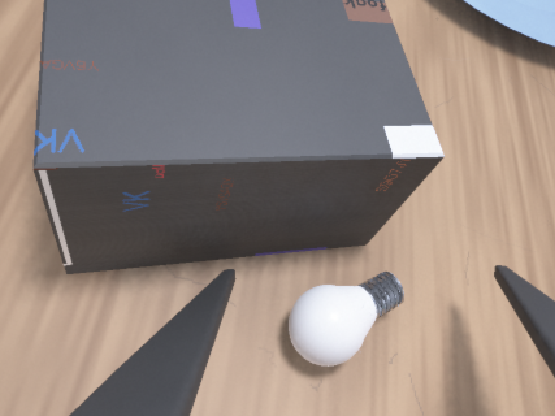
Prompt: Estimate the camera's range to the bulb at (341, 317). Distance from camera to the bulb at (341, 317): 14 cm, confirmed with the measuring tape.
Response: Depth: 14 cm.

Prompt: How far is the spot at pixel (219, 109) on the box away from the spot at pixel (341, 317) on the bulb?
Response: I get 6.4 cm.

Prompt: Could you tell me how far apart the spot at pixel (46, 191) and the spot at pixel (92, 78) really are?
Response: It comes to 2.6 cm.

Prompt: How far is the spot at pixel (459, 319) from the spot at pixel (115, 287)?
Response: It comes to 11.1 cm.

